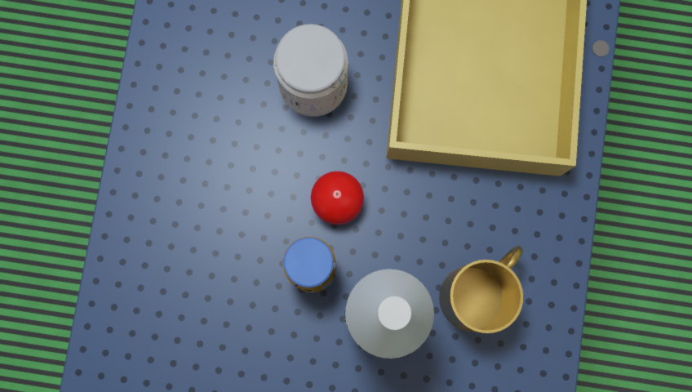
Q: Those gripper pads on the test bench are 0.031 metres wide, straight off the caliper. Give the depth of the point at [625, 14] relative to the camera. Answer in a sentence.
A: The camera sees the point at [625, 14] at a depth of 2.114 metres.
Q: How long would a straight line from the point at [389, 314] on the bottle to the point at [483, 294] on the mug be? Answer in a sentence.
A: A straight line from the point at [389, 314] on the bottle to the point at [483, 294] on the mug would be 0.336 metres long.
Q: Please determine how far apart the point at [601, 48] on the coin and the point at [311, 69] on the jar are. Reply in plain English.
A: Straight-line distance, the point at [601, 48] on the coin to the point at [311, 69] on the jar: 0.399 metres.
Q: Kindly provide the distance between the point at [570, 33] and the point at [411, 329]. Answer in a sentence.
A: The 3D distance between the point at [570, 33] and the point at [411, 329] comes to 0.491 metres.
